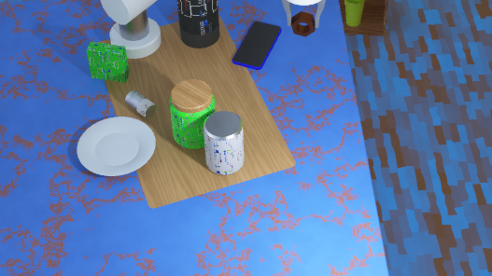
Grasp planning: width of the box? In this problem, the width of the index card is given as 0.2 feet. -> 0.3 feet, roughly.
